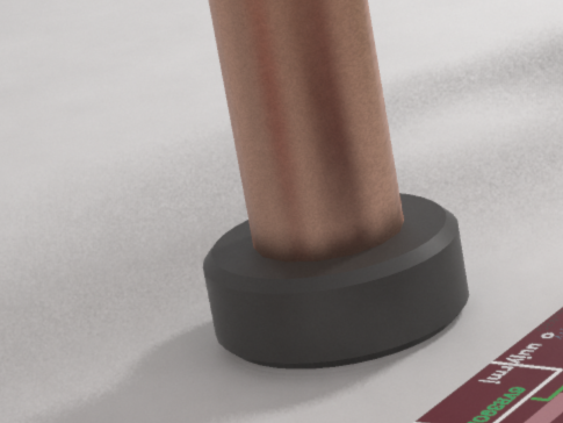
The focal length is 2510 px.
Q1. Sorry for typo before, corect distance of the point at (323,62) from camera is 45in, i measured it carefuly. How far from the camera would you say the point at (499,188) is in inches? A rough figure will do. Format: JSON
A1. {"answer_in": 54}

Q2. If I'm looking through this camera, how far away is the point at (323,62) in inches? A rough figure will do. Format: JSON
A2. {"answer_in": 45}

